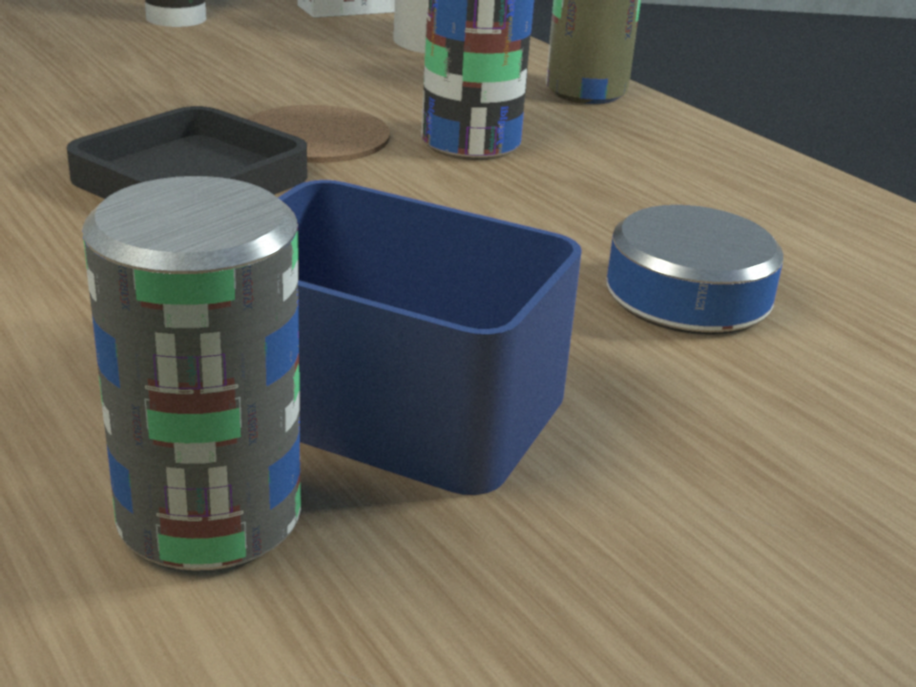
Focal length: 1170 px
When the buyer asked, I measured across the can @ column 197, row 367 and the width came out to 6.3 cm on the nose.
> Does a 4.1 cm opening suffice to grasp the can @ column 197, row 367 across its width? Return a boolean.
False
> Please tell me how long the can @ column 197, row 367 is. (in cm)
Approx. 13.1 cm
